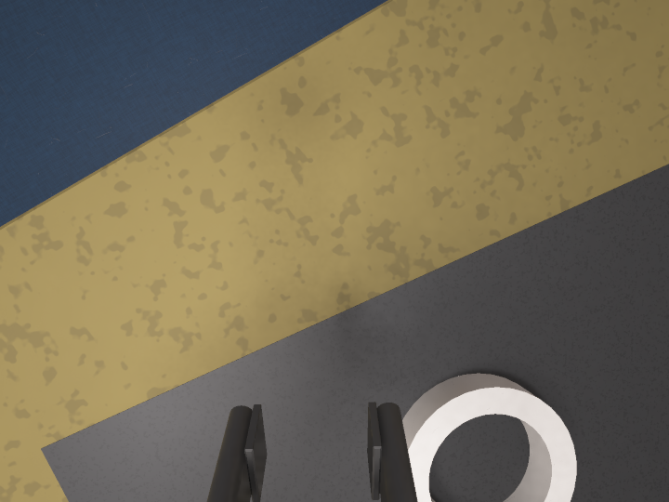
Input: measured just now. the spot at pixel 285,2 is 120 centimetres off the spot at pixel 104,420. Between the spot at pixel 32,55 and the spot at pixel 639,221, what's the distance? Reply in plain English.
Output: Measured in 3D, the distance from the spot at pixel 32,55 to the spot at pixel 639,221 is 136.6 centimetres.
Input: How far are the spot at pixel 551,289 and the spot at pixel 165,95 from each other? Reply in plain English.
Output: A straight line from the spot at pixel 551,289 to the spot at pixel 165,95 would be 113.8 centimetres long.
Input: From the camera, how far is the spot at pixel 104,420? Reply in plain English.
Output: Measured from the camera, the spot at pixel 104,420 is 28.7 centimetres away.
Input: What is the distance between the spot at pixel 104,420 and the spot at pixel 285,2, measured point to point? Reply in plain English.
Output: Taking depth into account, the spot at pixel 104,420 and the spot at pixel 285,2 are 120 centimetres apart.
